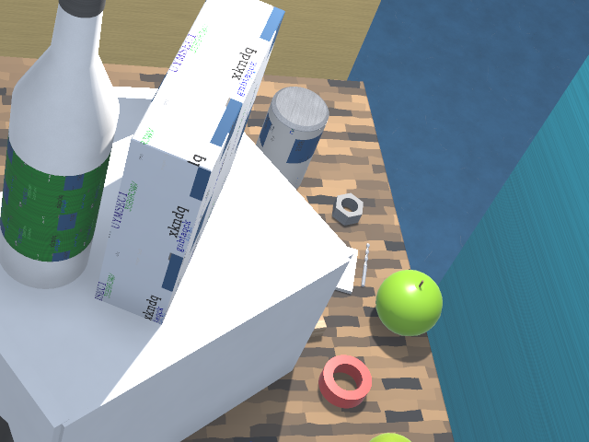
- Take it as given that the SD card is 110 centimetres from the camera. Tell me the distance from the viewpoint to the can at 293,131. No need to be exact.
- 123 centimetres
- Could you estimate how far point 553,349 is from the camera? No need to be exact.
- 158 centimetres
